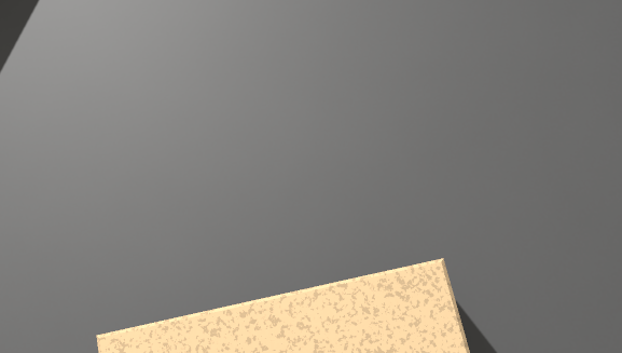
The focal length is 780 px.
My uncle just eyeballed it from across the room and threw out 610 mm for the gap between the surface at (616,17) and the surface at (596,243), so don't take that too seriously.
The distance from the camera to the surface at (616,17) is 208 mm.
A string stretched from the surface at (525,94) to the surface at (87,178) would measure 117 mm.
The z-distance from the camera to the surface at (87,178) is 206 mm.
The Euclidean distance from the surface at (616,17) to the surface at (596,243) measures 60 mm.
